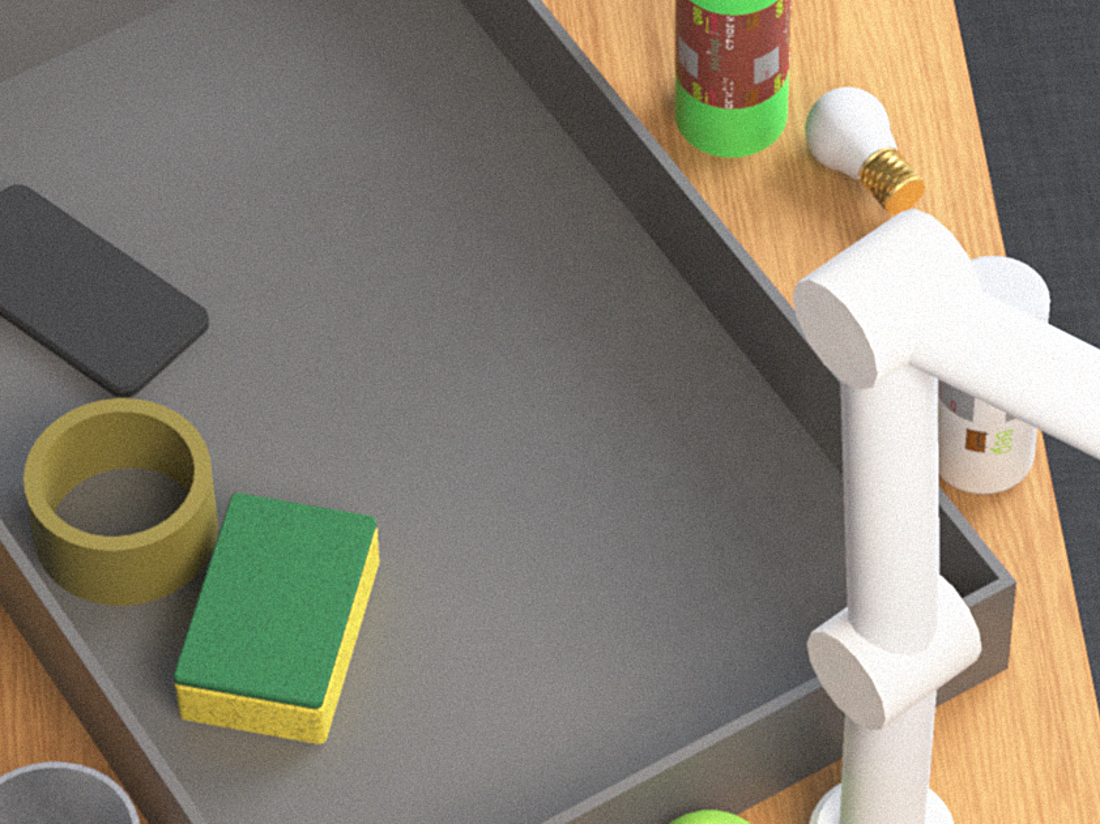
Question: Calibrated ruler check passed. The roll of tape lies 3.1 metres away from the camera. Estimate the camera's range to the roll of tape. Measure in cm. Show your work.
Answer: Distance from the camera = 310.0 cm, as given
No estimate is needed, so the answer is 310.0 cm.
